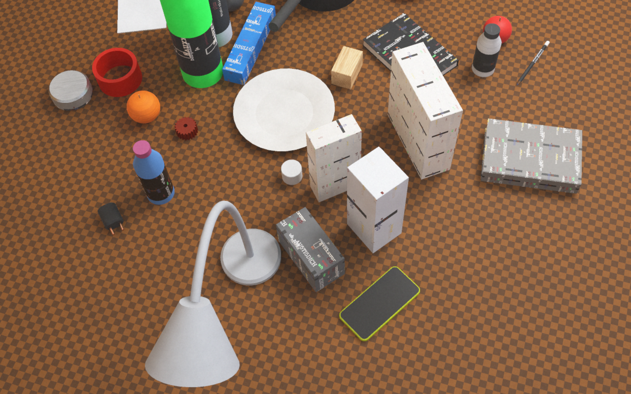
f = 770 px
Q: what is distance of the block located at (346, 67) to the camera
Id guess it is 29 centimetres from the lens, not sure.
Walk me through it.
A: Real size ≈ 5.1 cm
Edges: (335, 62), (358, 72)
Size in the image = √((358 - 335)² + (72 - 62)²) = 25 px
Depth = focal length · real size / size in the image = 770 · 5.1 / 25 = 157.1 cm
